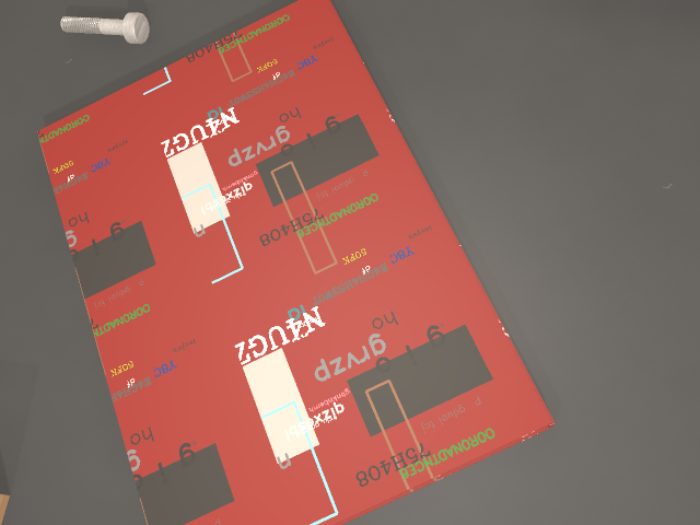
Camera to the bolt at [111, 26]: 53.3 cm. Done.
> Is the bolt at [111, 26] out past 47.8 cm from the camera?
yep
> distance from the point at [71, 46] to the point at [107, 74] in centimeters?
4.2
